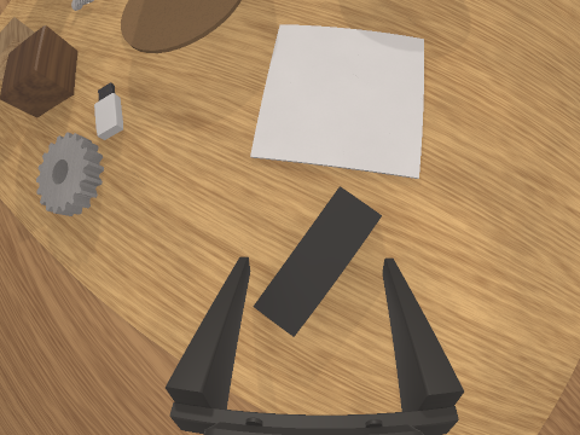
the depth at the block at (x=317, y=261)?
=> 150 mm
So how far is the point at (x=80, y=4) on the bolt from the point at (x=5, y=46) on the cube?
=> 78 mm
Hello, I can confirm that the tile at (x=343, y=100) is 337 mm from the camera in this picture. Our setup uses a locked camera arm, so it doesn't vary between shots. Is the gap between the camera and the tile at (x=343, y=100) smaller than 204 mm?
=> no
